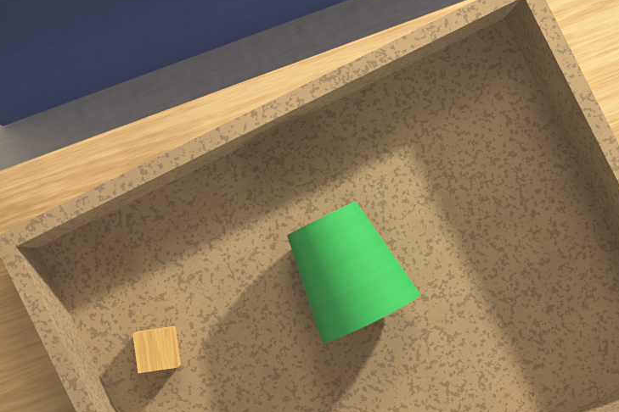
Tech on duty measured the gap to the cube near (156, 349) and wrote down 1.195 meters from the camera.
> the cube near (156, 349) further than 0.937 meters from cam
Yep
